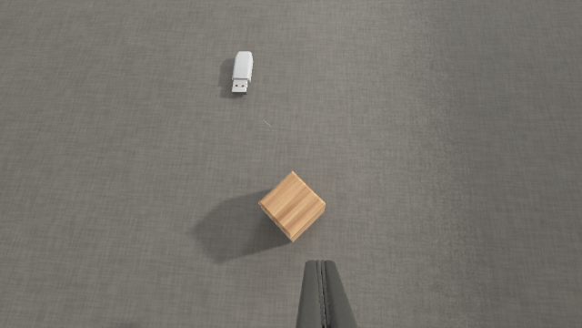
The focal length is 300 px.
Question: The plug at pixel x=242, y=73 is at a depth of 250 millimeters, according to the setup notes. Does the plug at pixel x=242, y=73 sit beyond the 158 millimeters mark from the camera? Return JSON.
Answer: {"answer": true}

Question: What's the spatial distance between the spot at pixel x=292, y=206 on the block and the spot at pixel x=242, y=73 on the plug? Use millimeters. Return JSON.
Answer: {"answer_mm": 125}

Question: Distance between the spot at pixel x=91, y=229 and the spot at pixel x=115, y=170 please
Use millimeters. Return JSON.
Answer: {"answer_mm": 46}

